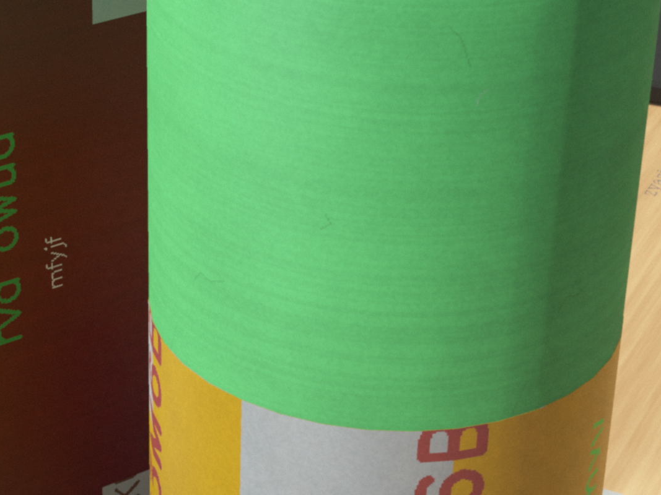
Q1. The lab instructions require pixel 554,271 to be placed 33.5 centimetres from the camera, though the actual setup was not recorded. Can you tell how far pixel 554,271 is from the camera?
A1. about 35.5 centimetres

